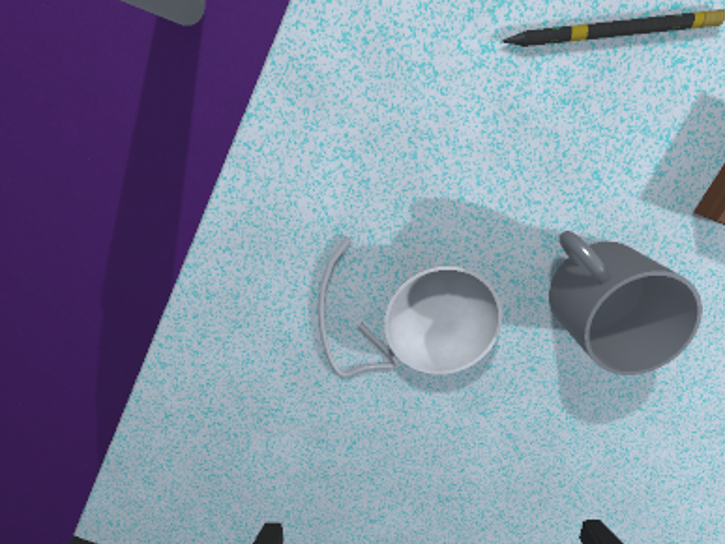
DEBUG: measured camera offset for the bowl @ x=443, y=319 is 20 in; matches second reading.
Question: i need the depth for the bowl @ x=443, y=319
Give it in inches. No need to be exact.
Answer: 20 in

